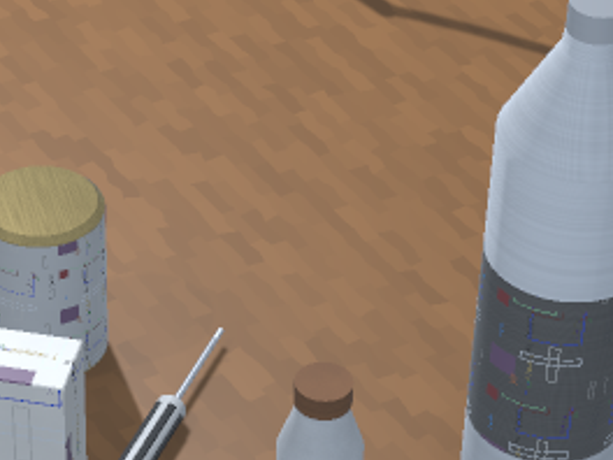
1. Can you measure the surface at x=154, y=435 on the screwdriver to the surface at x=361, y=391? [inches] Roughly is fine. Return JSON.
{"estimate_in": 5}
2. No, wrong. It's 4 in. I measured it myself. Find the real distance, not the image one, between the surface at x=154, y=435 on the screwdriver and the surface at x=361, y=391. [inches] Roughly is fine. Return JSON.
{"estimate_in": 4}
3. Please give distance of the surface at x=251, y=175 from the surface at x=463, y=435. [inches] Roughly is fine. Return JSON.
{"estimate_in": 9}
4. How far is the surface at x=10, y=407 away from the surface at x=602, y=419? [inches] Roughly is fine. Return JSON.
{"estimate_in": 10}
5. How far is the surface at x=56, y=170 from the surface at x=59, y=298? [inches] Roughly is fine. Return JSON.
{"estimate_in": 2}
